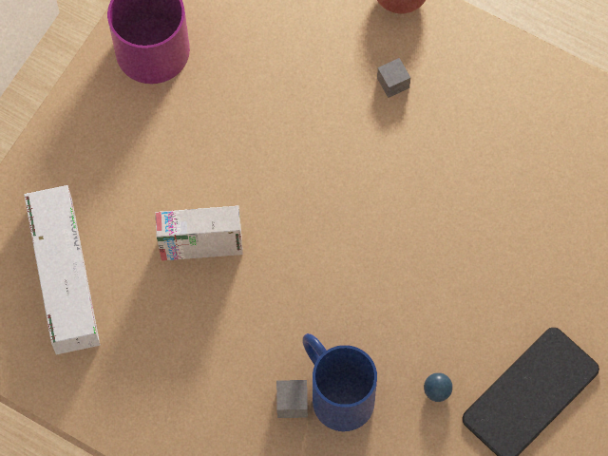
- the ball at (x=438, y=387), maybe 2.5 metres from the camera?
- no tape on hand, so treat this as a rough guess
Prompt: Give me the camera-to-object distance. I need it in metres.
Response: 2.03 metres

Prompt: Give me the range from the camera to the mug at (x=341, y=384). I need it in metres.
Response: 2.06 metres

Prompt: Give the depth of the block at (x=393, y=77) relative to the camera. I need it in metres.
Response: 2.17 metres

